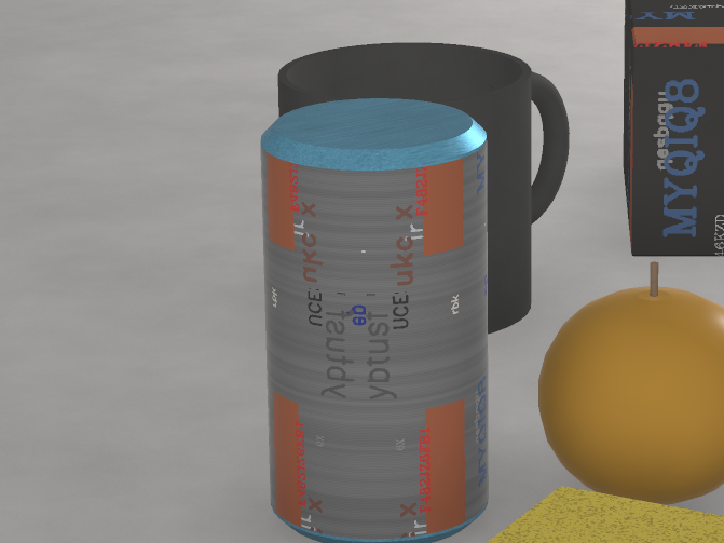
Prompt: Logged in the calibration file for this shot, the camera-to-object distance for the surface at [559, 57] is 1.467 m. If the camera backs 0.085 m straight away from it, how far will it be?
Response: 1.552 m

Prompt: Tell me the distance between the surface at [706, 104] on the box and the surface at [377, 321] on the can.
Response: 0.311 m

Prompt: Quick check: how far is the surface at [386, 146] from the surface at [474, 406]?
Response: 0.086 m

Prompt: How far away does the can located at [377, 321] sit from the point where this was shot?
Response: 0.866 m

